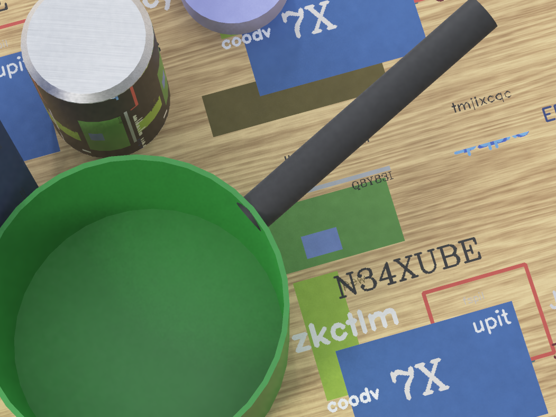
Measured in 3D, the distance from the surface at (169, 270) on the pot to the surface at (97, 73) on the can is 14 cm.
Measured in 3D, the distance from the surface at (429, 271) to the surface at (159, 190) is 17 cm.
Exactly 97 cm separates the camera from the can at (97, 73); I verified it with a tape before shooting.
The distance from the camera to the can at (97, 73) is 97 cm.
